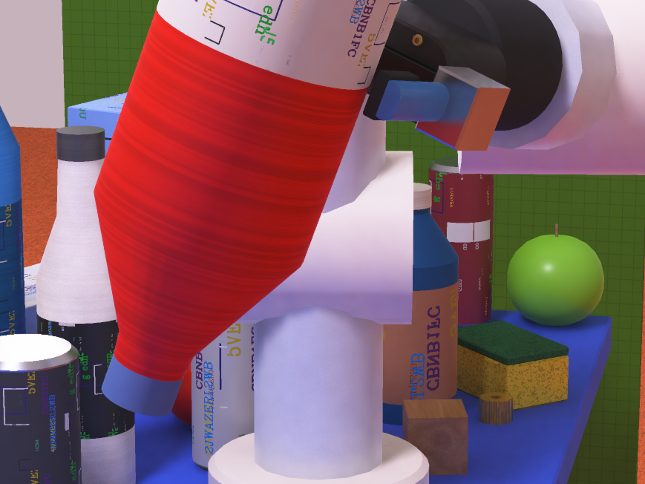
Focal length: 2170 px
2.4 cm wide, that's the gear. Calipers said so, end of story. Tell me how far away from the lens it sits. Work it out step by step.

True size = 2.4 cm, as given
Edge pixels: (478, 408), (512, 408)
Size in pixels = 512 - 478 = 34 px
Distance = focal length · true size / size in pixels = 2170 · 2.4 / 34 = 153.2 cm
